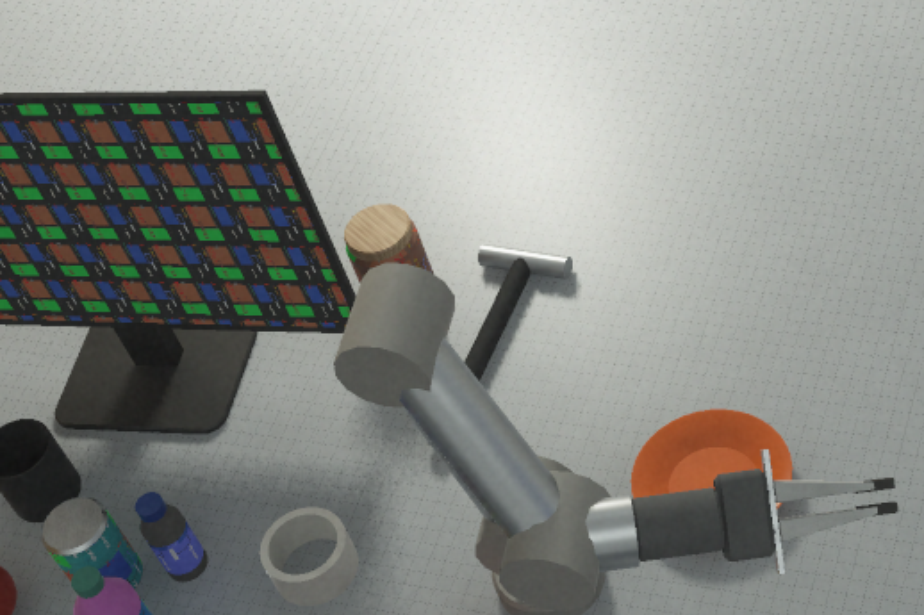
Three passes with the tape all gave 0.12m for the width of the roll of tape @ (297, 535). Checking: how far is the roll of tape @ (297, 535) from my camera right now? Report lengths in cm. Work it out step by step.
True span = 12.0 cm (given)
Edges: (270, 576), (348, 537)
Apparent span = √((348 − 270)² + (576 − 537)²) = 87 px
Focal length ≈ 1950 px
Distance = focal length × true span ÷ apparent span = 1950 × 12.0 ÷ 87 = 269.0 cm
